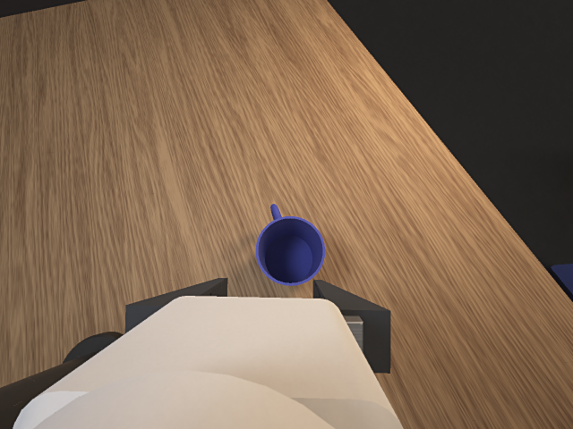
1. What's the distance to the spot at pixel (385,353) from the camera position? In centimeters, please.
8.7
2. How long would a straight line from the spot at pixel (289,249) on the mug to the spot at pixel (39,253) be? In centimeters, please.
43
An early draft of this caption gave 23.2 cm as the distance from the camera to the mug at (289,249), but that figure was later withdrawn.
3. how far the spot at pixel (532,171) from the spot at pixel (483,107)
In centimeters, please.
62.7
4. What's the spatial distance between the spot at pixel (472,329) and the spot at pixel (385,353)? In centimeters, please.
35.6
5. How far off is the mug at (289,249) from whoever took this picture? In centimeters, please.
34.6
